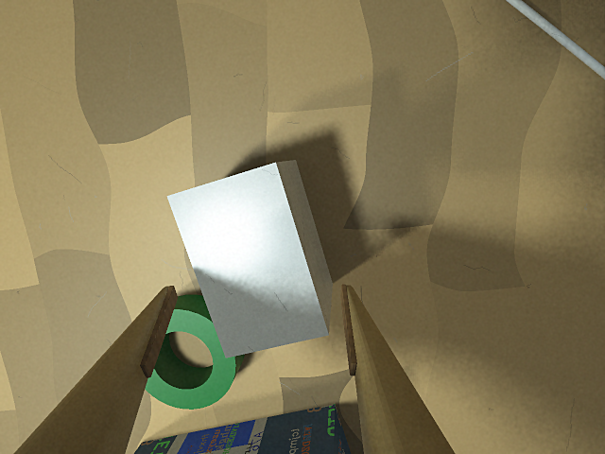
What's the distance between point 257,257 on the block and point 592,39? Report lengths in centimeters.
16.5

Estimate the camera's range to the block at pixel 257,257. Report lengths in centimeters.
12.8

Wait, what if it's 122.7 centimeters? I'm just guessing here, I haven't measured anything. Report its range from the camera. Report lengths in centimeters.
12.8

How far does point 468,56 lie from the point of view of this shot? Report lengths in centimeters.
15.6

